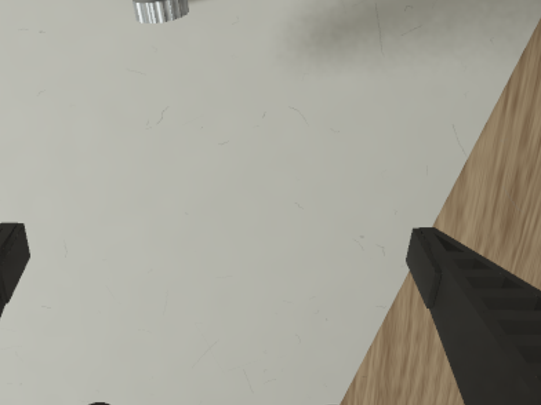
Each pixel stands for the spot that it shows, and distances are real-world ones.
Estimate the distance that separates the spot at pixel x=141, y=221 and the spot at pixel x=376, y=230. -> 110 mm.
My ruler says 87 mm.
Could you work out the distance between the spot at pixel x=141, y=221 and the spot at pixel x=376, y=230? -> 87 mm.
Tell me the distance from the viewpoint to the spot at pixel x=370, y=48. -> 174 mm.
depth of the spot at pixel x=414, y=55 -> 176 mm.
